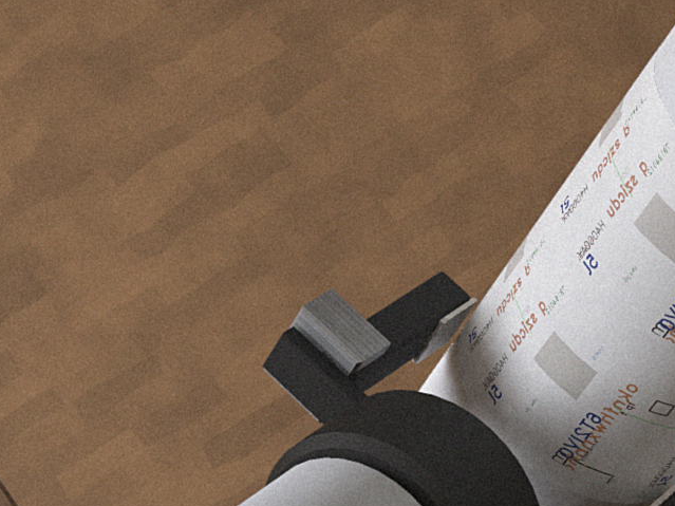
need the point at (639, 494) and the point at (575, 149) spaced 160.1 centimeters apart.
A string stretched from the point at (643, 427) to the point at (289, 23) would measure 143.1 centimeters.
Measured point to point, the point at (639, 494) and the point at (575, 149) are 135.9 centimeters apart.
